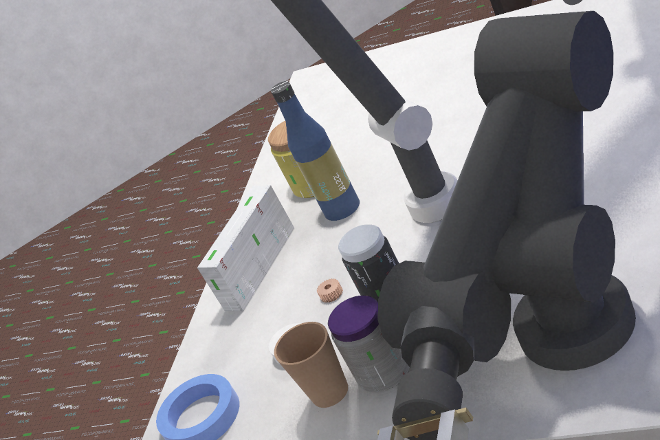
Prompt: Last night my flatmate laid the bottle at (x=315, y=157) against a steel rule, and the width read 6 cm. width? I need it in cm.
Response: 6

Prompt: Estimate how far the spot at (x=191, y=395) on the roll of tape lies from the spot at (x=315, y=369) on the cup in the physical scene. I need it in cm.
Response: 24

